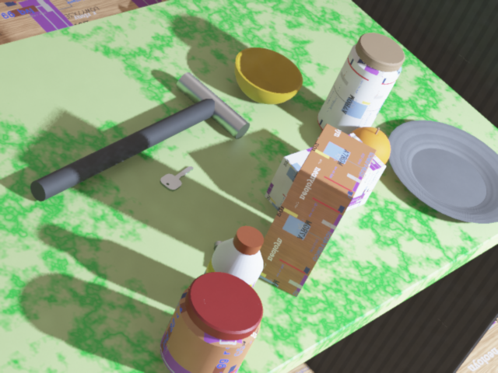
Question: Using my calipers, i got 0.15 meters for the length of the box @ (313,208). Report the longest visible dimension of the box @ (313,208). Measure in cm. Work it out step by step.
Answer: True span = 15.0 cm, as given
Answer: 15.0 cm
